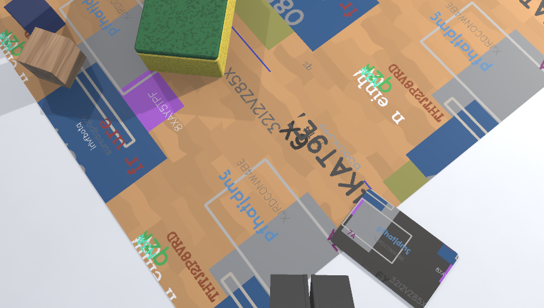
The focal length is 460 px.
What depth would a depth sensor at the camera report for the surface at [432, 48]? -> 40.9 centimetres
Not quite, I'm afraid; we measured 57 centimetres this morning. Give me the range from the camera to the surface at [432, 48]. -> 57 centimetres
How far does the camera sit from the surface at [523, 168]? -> 52.6 centimetres
